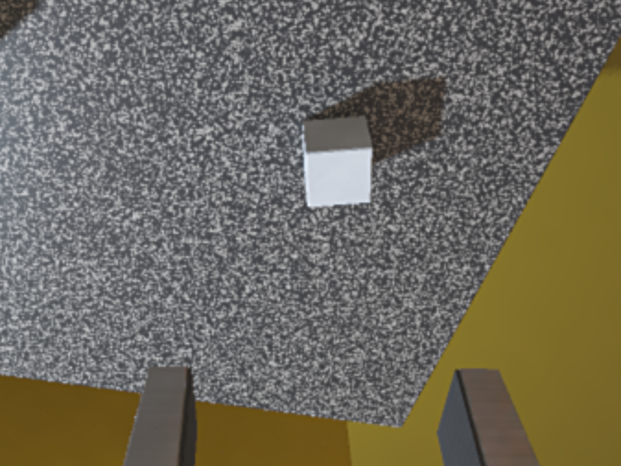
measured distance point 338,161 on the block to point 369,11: 8 cm.
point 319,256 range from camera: 47 cm.
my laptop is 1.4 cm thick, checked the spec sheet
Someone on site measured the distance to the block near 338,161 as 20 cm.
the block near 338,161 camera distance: 20 cm.
